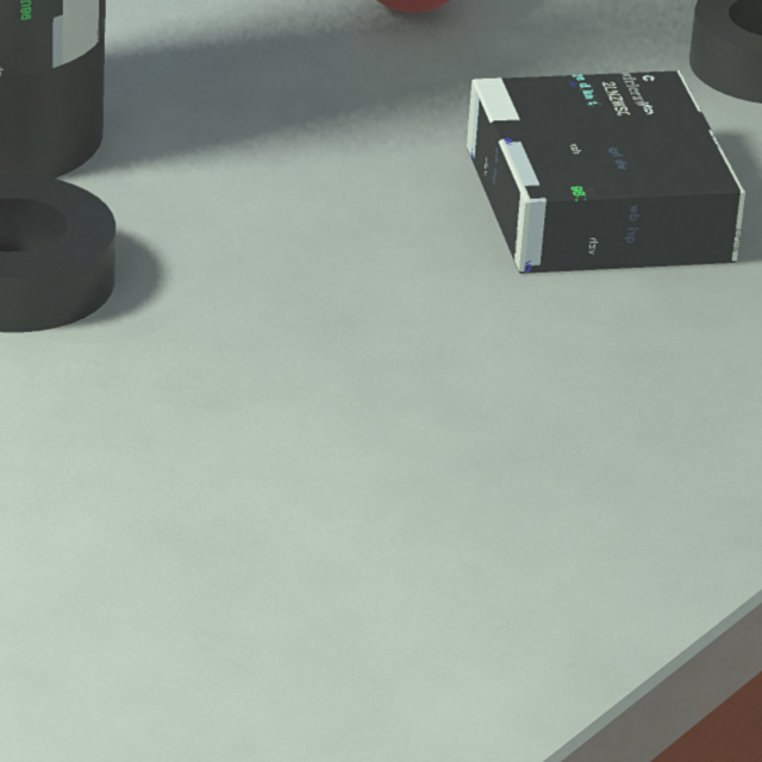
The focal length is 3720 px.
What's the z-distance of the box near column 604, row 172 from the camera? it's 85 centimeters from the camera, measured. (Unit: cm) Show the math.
Distance ≈ 85.0 cm, as given
So the depth is 85.0 cm.
